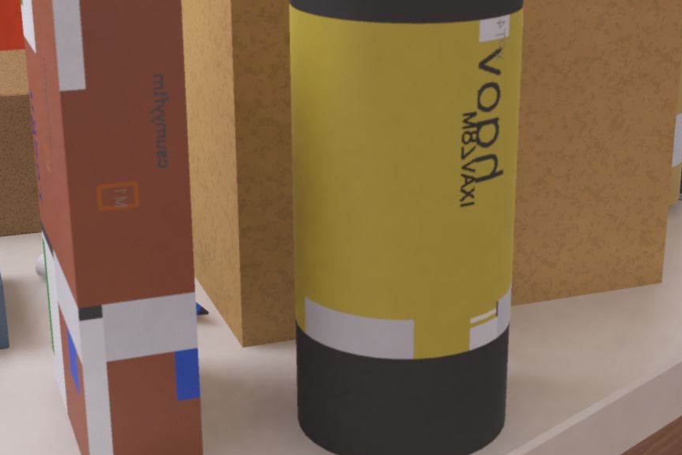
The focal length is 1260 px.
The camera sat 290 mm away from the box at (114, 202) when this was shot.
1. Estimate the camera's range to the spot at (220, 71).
374 mm.
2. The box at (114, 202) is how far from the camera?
290 mm.
